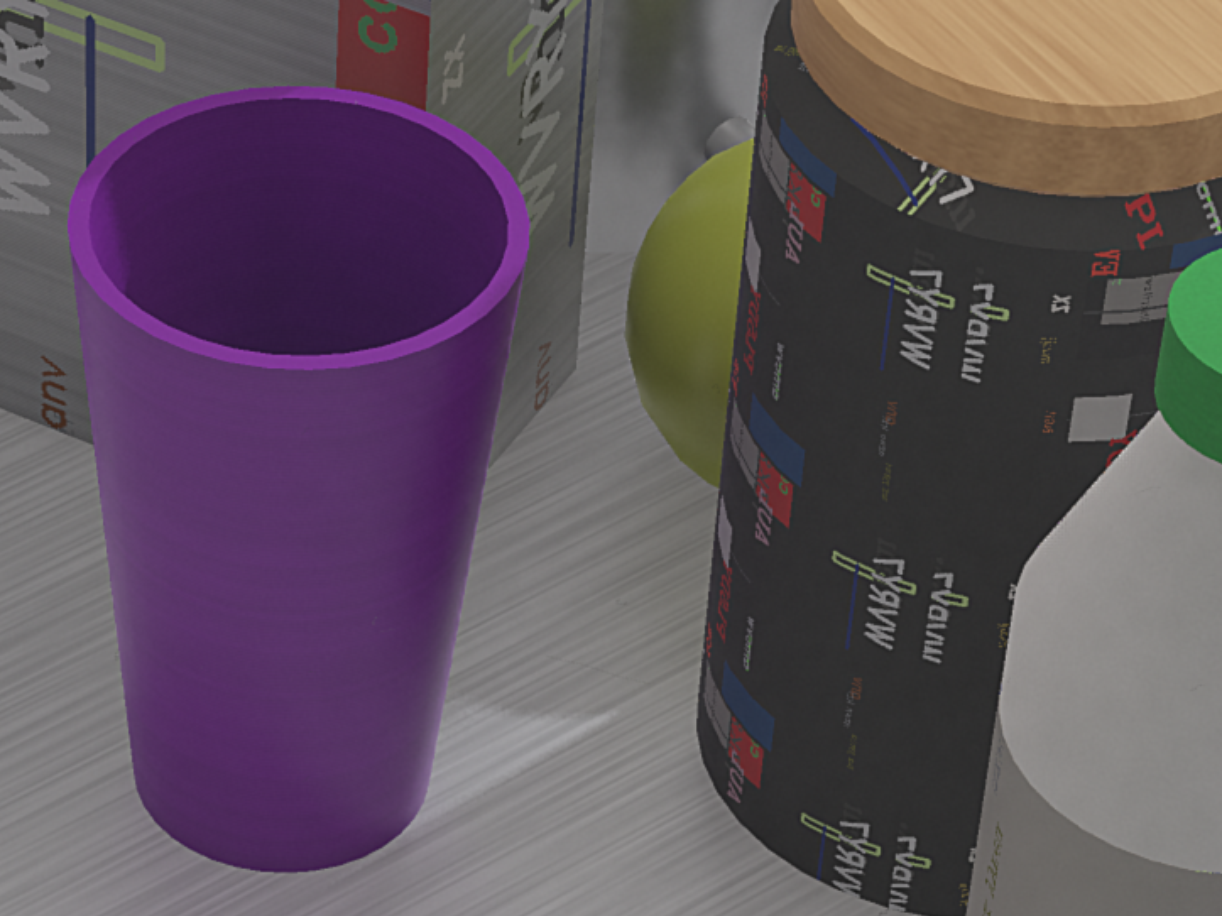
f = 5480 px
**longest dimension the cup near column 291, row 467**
About 0.118 meters.

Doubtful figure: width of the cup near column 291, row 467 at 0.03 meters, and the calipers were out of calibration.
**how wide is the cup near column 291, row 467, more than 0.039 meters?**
Yes.

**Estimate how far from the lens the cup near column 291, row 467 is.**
About 0.764 meters.

